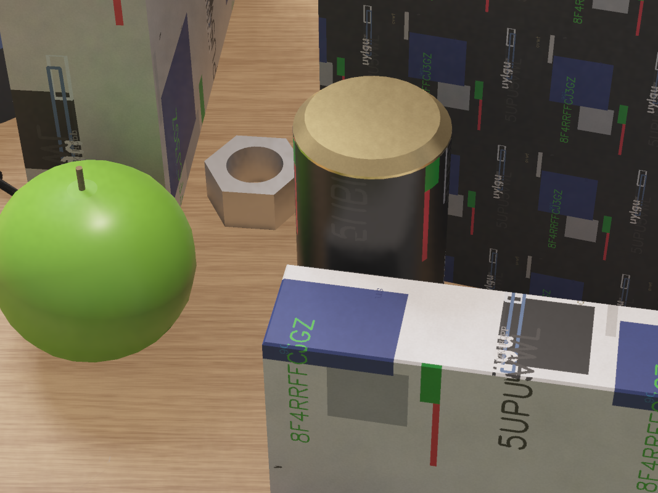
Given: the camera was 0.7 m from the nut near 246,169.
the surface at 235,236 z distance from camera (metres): 0.68
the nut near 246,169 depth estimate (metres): 0.7
